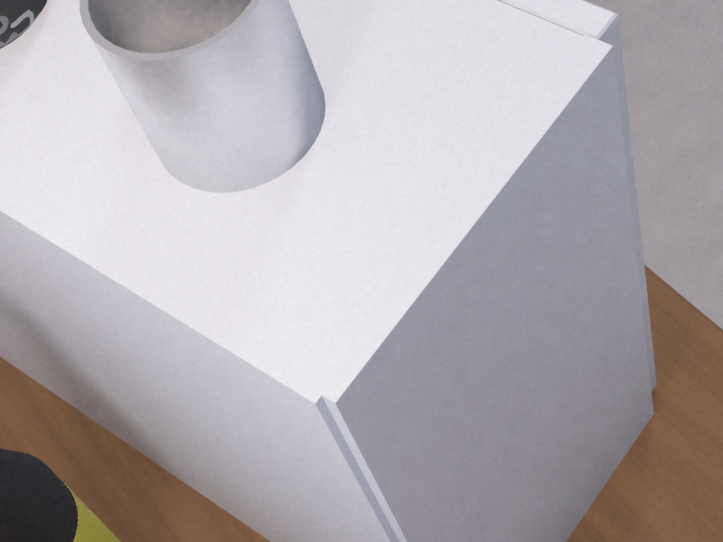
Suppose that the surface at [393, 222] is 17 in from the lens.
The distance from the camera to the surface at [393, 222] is 17 in.
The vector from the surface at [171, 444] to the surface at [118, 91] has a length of 7.8 in.
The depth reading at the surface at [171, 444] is 24.8 in.
